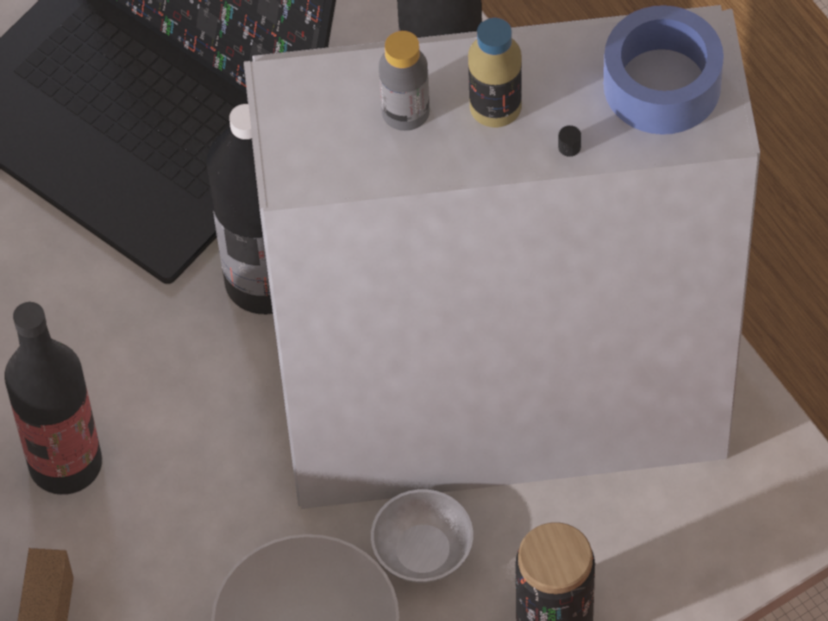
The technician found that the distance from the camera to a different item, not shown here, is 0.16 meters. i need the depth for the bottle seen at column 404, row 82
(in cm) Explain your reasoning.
Physical size ≈ 4.2 cm
Opposite edges: (380, 82), (428, 79)
Size in pixels = √((428 - 380)² + (82 - 79)²) = 48 px
Focal length ≈ 3550 px
Depth = focal length × physical size / size in pixels = 3550 × 4.2 / 48 = 310.6 cm
